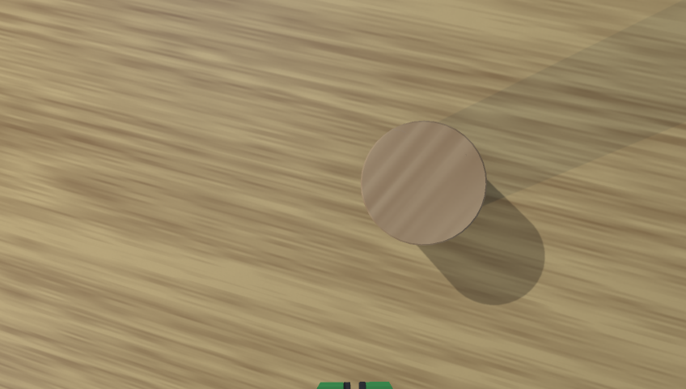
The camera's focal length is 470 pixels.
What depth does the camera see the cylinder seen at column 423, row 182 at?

12.6 cm

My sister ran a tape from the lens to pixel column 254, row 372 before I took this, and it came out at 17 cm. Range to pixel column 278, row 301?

16.8 cm

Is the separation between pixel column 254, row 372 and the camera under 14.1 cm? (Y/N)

N

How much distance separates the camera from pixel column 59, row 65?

17.8 cm

